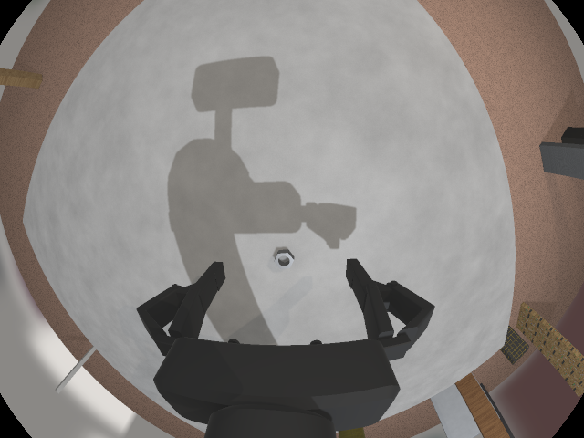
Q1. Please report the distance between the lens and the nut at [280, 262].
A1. About 19.8 cm

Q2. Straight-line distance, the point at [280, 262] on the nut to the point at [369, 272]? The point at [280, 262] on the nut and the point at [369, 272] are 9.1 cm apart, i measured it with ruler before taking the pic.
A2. 9.1 cm

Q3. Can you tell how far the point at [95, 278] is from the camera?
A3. About 22.6 cm

